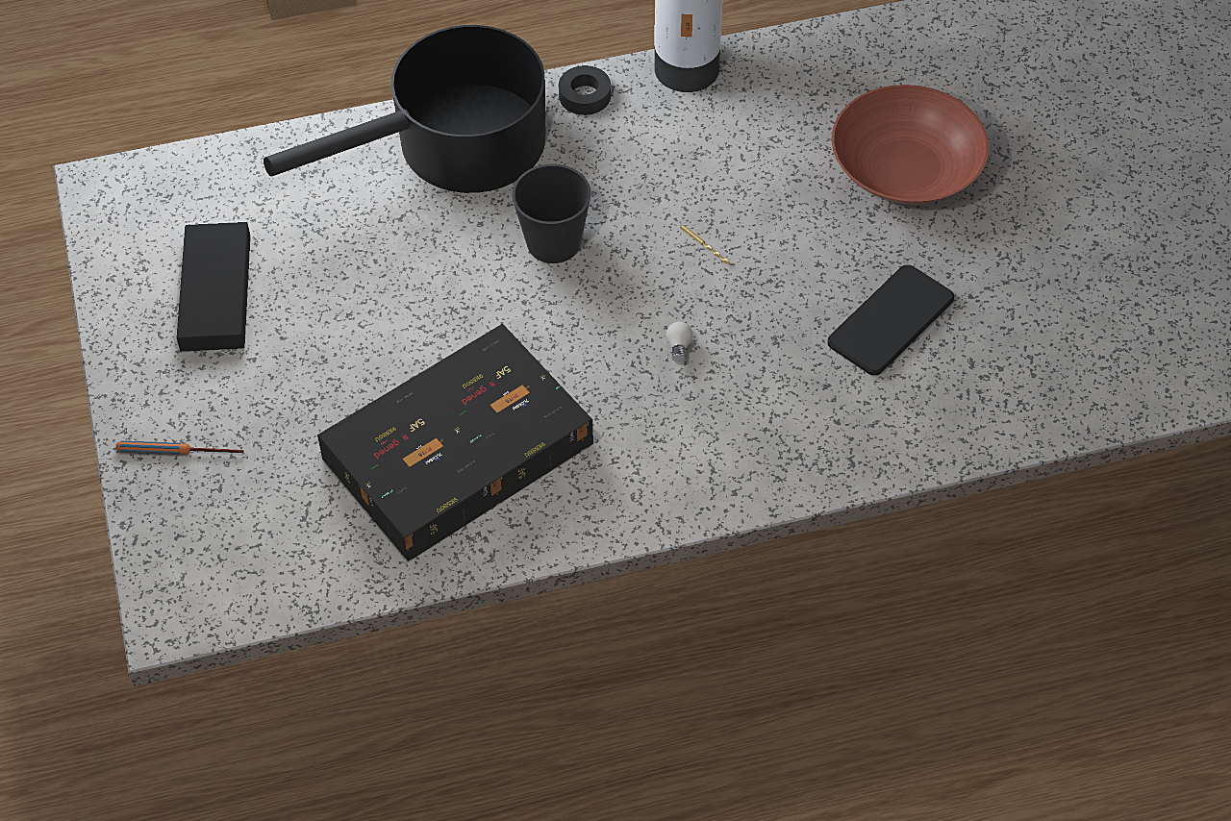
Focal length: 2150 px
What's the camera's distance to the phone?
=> Roughly 2.28 metres.
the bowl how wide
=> Around 0.17 metres, I'd say.
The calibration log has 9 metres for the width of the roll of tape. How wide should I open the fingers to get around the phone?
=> 0.07 metres or so.
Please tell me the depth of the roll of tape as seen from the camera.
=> Somewhere near 2.45 metres.
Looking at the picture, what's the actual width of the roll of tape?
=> I think there's been a mix-up: it looks like 0.06 metres, not 9 metres.
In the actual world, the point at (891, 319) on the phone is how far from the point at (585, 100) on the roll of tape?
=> 0.45 metres or so.
